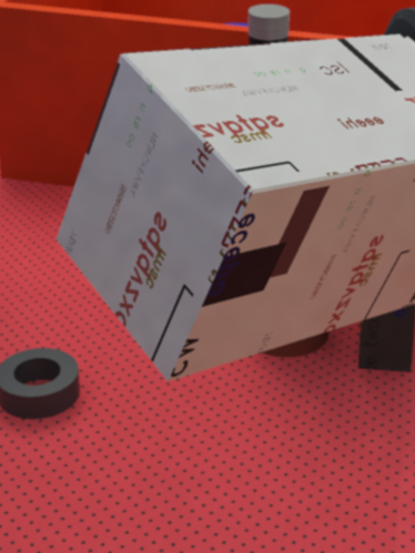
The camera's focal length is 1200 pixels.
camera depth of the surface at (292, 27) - 124.3 cm
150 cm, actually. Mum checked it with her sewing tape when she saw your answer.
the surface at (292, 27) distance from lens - 150 cm
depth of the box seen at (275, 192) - 39.8 cm
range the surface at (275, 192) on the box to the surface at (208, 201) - 2.4 cm
